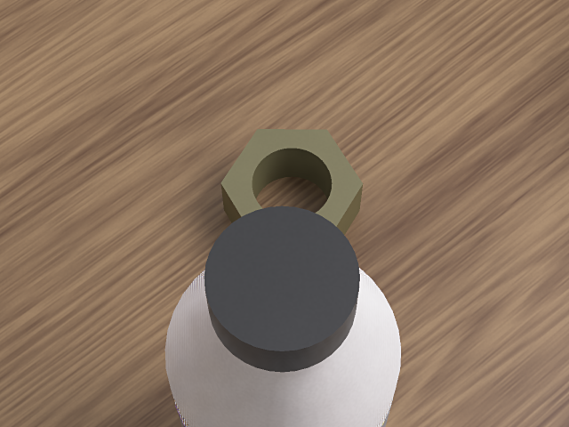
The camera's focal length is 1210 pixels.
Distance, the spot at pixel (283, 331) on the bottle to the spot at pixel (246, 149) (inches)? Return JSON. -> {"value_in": 6.4}
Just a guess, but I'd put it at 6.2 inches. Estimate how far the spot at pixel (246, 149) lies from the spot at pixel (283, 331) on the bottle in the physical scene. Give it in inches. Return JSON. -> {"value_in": 6.4}
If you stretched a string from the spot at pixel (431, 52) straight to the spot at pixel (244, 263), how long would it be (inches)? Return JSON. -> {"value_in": 8.2}
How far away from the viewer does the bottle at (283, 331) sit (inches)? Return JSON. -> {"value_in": 9}
